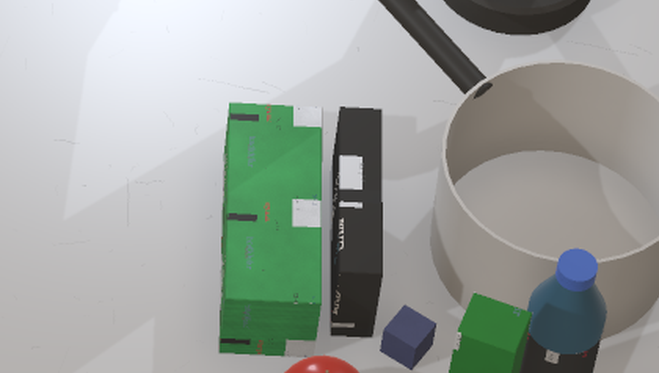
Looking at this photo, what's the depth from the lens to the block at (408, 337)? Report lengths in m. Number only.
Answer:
3.08
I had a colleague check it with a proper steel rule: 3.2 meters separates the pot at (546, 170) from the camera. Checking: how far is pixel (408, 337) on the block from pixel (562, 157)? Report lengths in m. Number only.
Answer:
0.24
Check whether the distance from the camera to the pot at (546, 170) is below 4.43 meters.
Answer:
Yes.
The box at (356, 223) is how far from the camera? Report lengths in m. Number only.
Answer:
3.05
